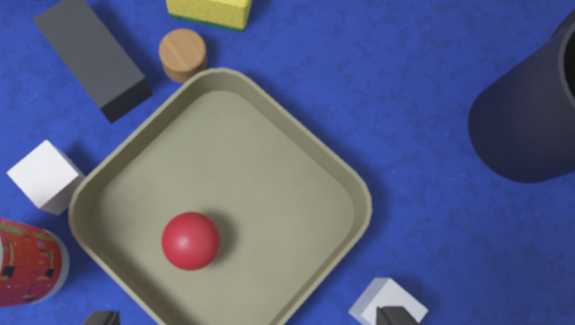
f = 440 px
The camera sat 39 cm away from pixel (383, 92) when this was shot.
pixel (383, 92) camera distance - 39 cm
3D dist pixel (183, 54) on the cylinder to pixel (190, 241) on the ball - 15 cm
